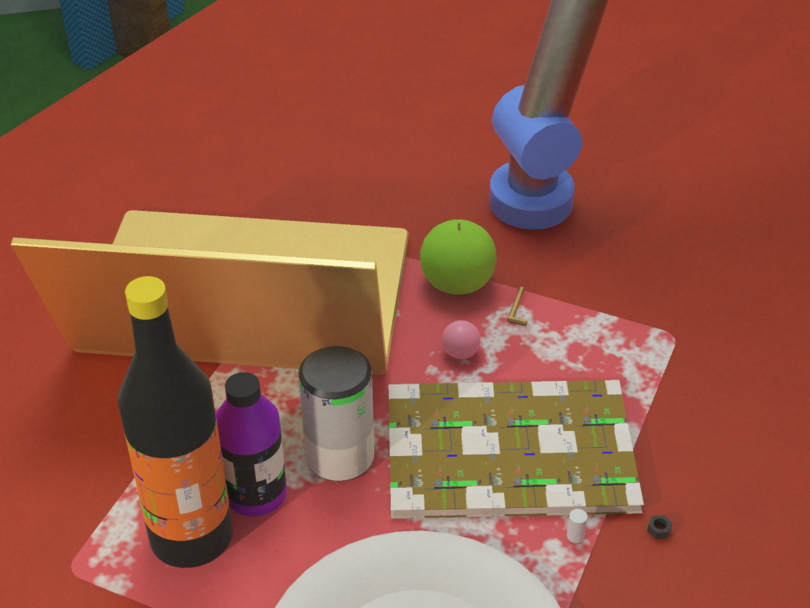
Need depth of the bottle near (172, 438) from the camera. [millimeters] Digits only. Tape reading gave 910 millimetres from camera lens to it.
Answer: 910
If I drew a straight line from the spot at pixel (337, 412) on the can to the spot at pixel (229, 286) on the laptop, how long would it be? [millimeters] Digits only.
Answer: 136
